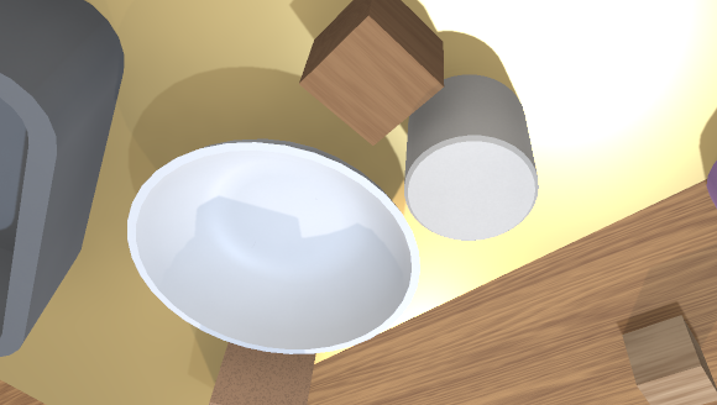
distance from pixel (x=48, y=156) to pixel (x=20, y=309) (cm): 7
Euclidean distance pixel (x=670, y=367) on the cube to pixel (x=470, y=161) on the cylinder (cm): 15
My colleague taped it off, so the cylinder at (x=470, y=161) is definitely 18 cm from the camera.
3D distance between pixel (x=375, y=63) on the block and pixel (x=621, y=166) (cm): 10
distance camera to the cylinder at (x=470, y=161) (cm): 18
